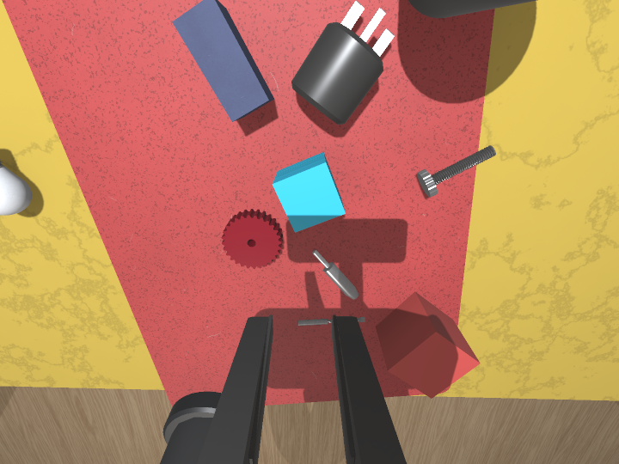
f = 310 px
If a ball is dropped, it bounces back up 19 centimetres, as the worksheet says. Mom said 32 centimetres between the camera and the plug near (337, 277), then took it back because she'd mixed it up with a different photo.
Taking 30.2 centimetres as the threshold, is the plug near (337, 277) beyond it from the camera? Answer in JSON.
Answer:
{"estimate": false}
